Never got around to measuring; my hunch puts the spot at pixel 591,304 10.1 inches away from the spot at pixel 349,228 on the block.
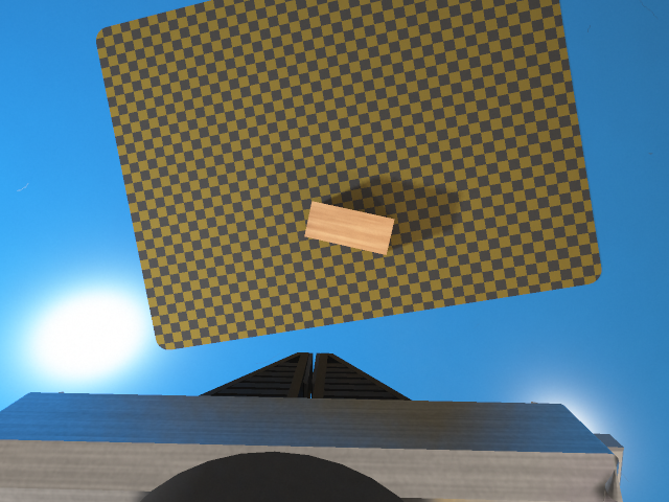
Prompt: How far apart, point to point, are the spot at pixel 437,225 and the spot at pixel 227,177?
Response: Around 7.4 inches

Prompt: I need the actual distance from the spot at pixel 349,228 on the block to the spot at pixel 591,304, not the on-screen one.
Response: Around 8.3 inches

